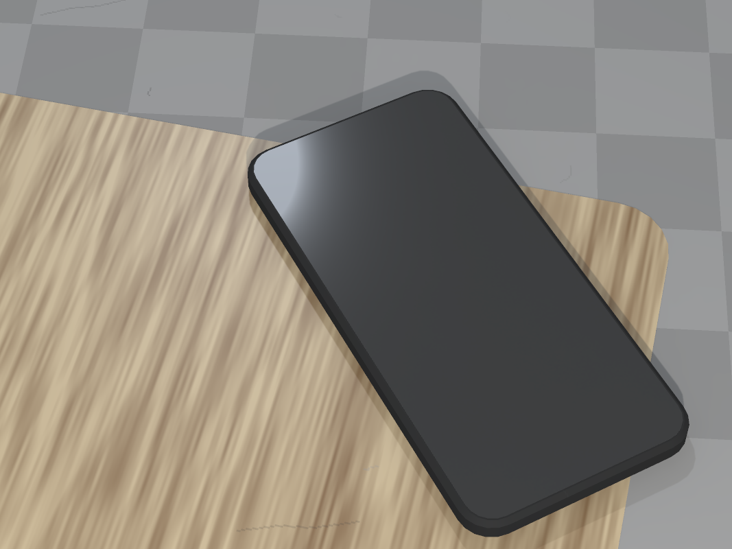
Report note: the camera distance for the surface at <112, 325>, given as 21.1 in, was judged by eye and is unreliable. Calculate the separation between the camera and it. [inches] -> 21.8
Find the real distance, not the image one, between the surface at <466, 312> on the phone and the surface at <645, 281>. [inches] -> 2.3
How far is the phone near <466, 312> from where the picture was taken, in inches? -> 21.6
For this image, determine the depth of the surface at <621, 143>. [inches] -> 23.5
